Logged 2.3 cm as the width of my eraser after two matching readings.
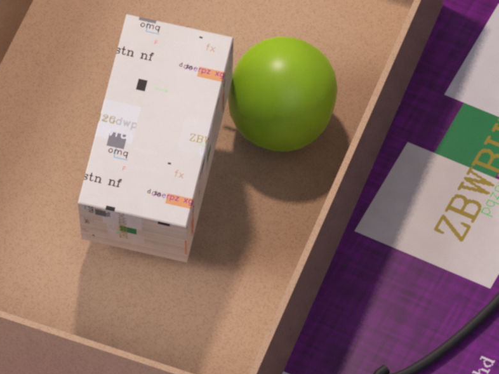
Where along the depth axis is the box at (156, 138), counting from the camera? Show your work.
Real size ~ 7.6 cm
Endpoints: (98, 123), (213, 152)
Size in the image = sqrt((213 - 98)**2 + (152 - 123)**2) = 119 px
Focal length ~ 3640 px
Depth = focal length * real size / size in the image = 3640 * 7.6 / 119 = 232.5 cm
